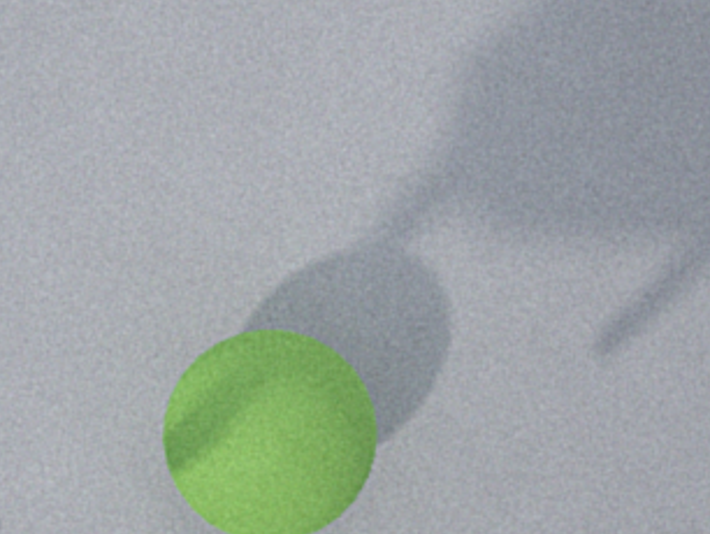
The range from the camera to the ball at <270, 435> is 0.135 meters.
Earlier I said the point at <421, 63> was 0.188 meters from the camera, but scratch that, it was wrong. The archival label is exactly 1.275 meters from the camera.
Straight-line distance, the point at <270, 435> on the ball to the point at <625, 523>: 0.122 meters.
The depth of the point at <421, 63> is 0.197 meters.
